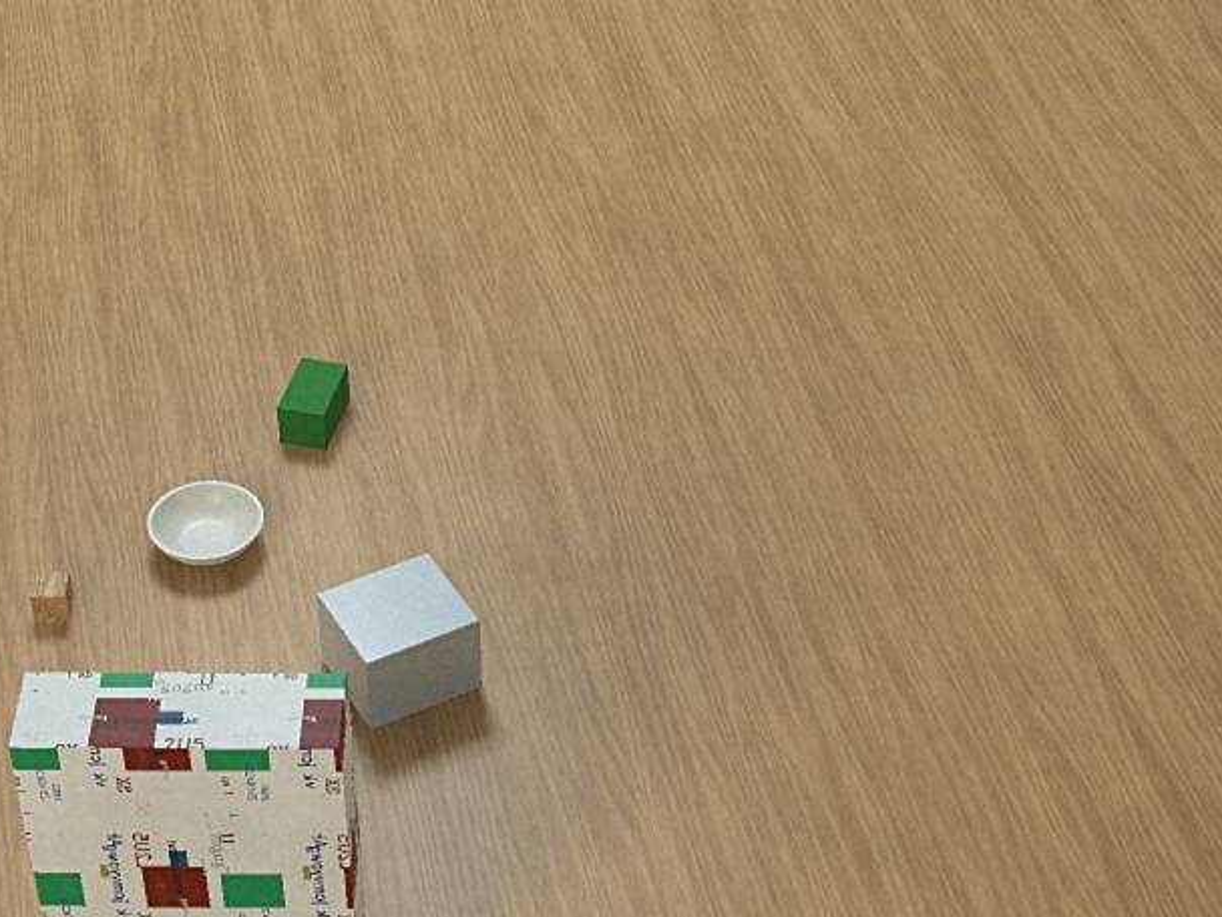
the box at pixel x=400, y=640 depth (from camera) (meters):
1.85
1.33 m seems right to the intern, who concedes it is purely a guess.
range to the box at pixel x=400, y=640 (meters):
1.85
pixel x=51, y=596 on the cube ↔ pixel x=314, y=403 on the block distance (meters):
0.27
